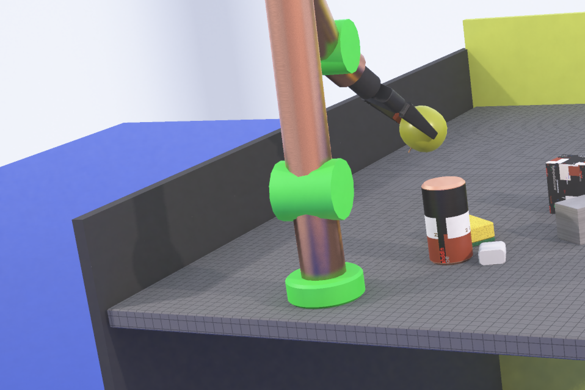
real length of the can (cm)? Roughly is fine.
13cm

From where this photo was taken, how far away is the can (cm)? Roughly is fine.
186cm

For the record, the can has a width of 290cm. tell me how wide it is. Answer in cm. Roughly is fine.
I think there's been a mix-up: it looks like 7cm, not 290cm.

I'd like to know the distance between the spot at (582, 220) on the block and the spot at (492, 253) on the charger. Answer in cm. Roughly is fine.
15cm

